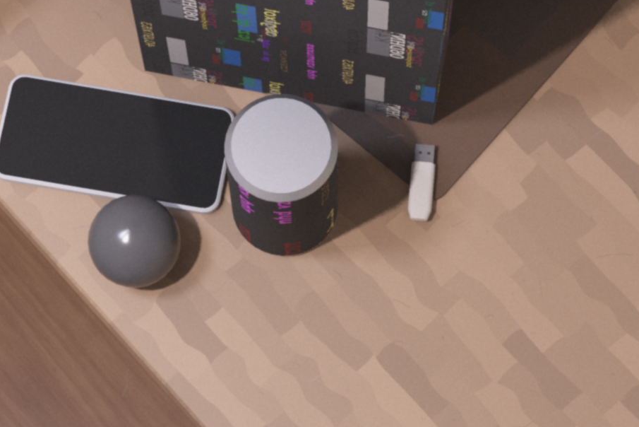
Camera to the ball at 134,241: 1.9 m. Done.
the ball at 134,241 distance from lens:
1.9 m
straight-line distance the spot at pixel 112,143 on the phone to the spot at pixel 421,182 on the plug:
0.24 m
